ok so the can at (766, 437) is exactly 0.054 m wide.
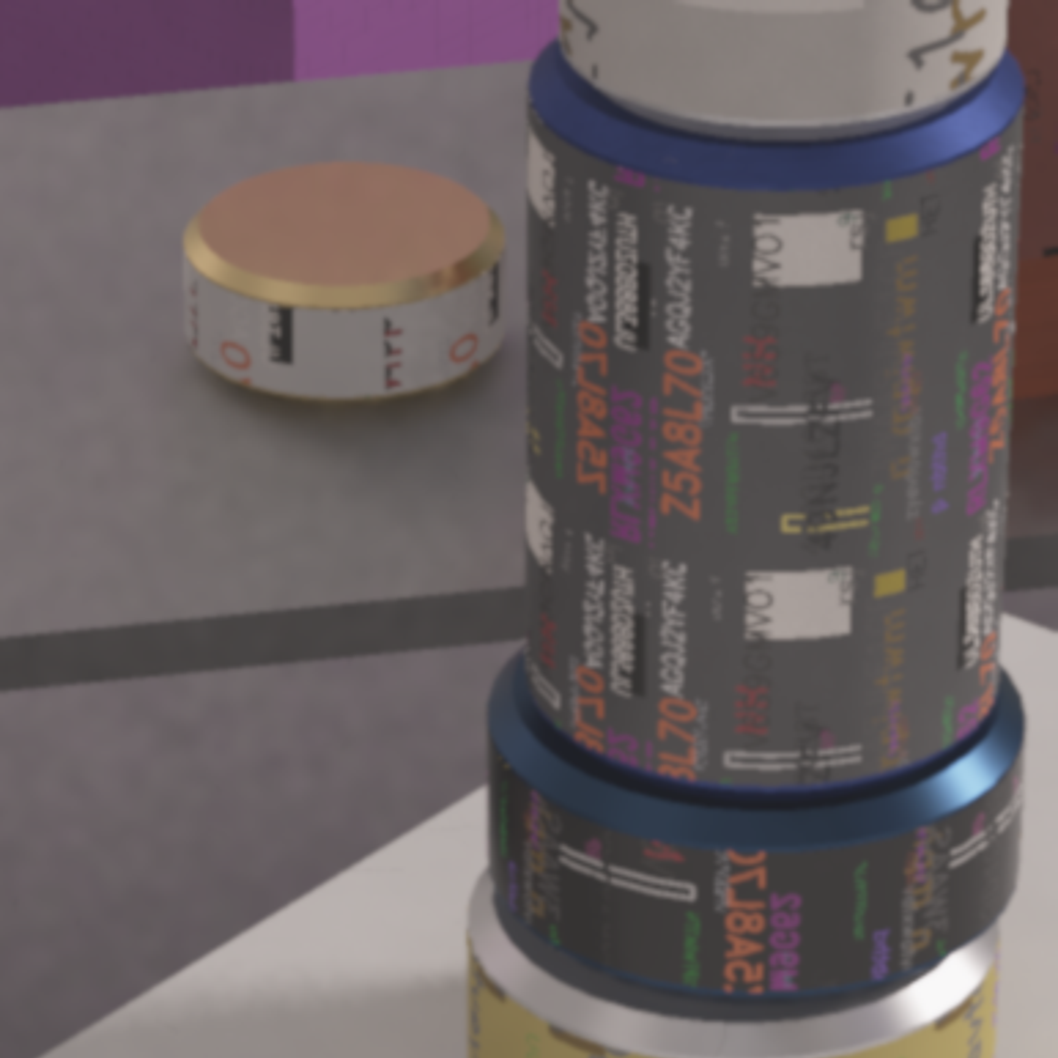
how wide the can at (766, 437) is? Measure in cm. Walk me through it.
True size: about 5.4 cm (as stated)
Answer: 5.4 cm
